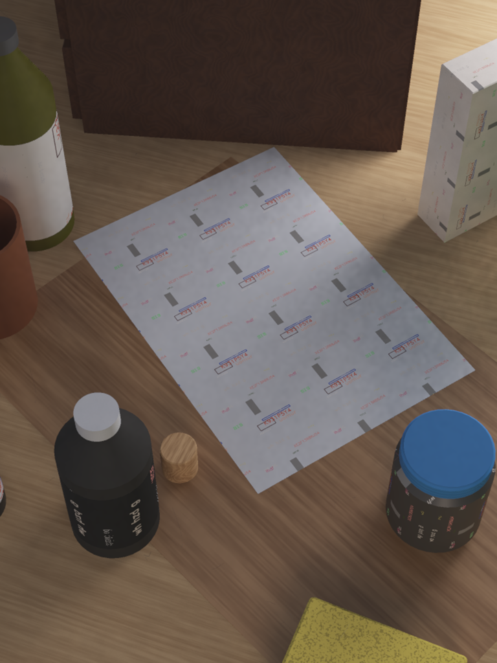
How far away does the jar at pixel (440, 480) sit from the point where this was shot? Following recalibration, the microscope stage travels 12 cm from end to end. 86.8 cm
